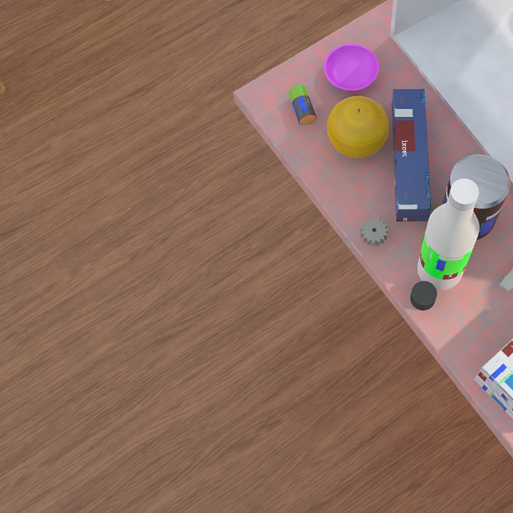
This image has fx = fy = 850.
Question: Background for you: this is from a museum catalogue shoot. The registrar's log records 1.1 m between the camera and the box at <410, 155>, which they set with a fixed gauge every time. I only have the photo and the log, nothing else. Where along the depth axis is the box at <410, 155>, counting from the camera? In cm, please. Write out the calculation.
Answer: Distance from the camera ≈ 110.0 cm (your figure)
No estimate is needed, so the answer is 110.0 cm.
